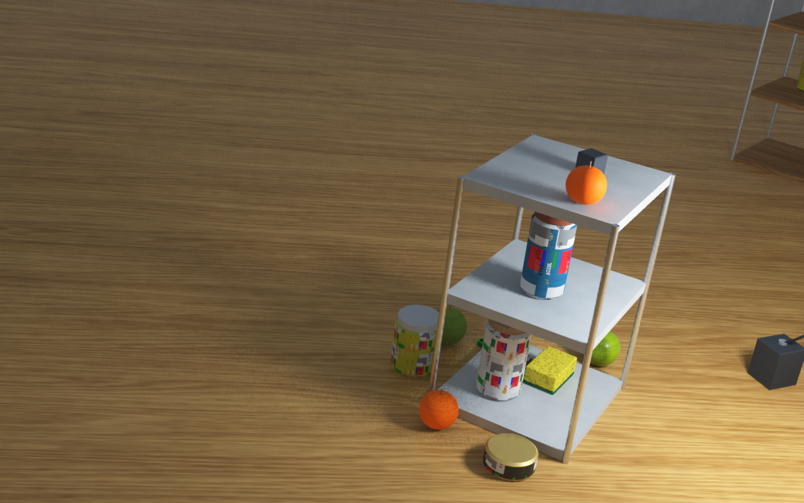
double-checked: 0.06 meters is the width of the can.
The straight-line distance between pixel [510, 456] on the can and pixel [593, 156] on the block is 0.35 meters.
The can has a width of 0.06 meters.
